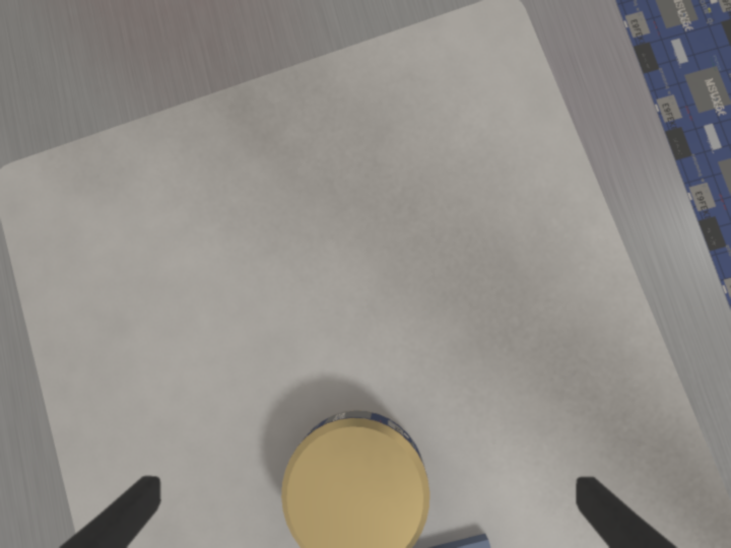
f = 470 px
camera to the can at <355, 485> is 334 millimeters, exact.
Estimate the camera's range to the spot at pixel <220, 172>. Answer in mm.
412 millimeters

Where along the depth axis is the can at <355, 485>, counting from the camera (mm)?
334 millimeters

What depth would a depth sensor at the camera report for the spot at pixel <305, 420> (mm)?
384 millimeters

